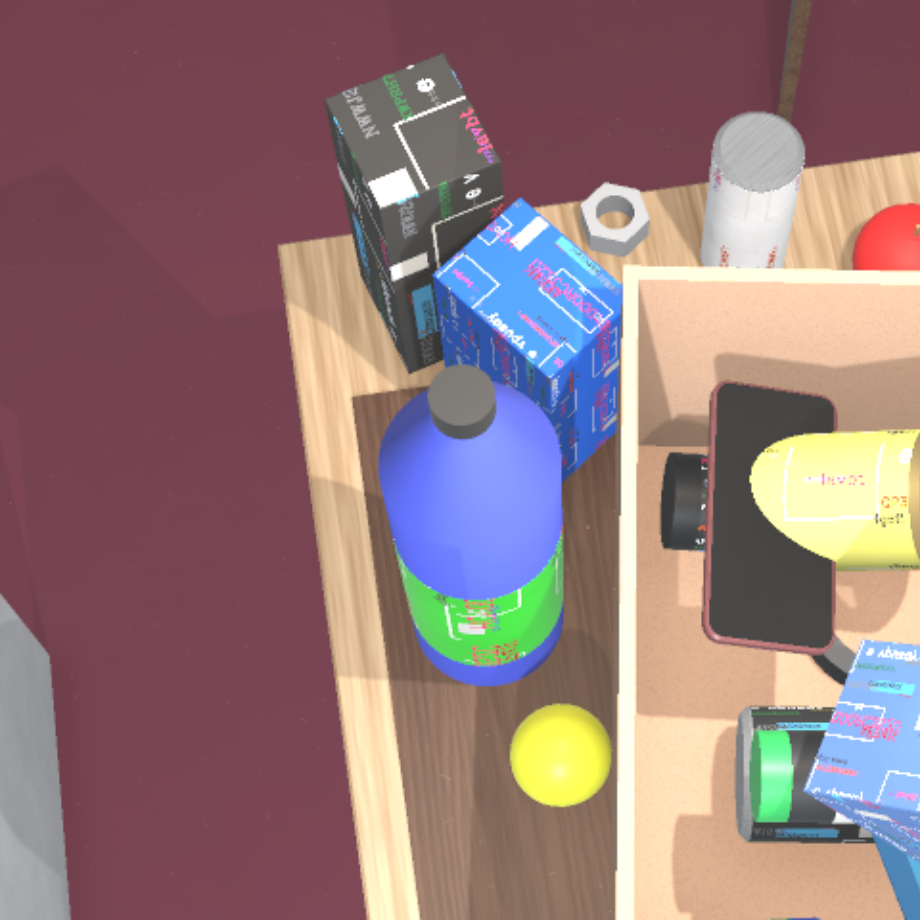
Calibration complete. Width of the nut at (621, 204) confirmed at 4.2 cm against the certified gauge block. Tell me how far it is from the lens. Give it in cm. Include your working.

Real size = 4.2 cm, as given
Edge pixels: (581, 219), (648, 219)
Size in pixels = 648 - 581 = 67 px
Focal length ≈ 2060 px
Depth = focal length · real size / size in pixels = 2060 · 4.2 / 67 = 129.1 cm
